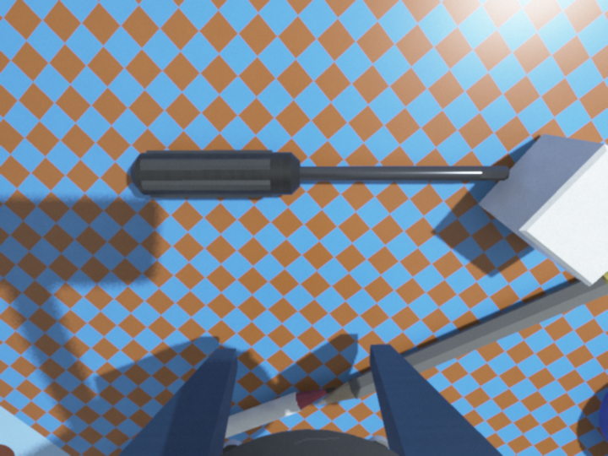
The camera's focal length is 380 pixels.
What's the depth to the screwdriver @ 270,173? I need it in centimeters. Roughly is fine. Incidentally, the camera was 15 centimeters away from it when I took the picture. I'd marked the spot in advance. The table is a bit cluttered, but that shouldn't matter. It's 15 centimeters away.
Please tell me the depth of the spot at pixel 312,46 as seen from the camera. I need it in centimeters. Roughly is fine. The camera is 15 centimeters from the spot at pixel 312,46.
